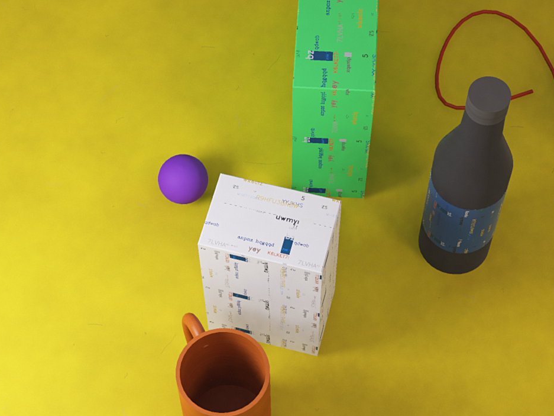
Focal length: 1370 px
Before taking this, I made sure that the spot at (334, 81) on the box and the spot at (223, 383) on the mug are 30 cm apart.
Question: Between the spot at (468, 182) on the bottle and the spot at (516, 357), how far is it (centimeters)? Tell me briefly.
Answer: I get 20.5 centimeters.

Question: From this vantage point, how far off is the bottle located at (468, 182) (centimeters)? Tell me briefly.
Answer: It's 118.9 centimeters away.

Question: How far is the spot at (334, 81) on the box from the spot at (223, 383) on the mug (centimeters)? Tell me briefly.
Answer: I get 30 centimeters.

